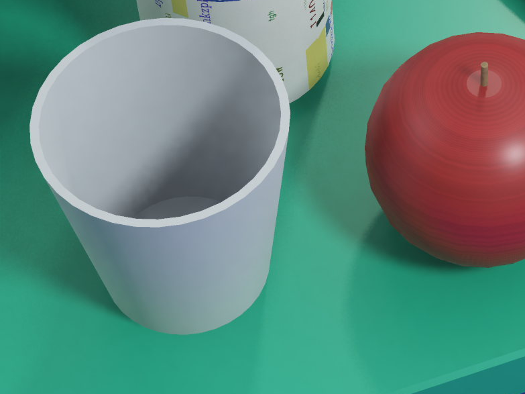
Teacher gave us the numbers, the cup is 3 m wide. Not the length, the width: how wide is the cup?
That 3 m doesn't fit this picture. I'd estimate 3 in.
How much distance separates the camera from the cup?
Its depth is about 31 in.
